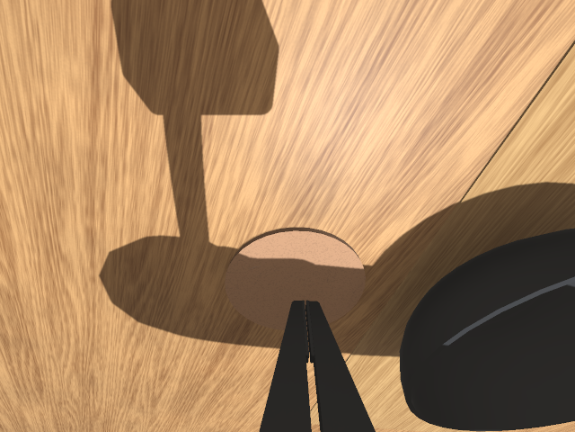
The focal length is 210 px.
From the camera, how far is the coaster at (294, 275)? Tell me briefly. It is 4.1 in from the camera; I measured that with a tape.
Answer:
The coaster at (294, 275) sits 4.1 in from the camera.
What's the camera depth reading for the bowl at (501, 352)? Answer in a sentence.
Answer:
The distance from the camera to the bowl at (501, 352) is 5.1 in.
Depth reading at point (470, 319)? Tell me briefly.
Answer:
The camera sees point (470, 319) at a depth of 2.6 in.
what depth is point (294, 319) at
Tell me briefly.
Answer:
The camera depth at point (294, 319) is 3.3 in.
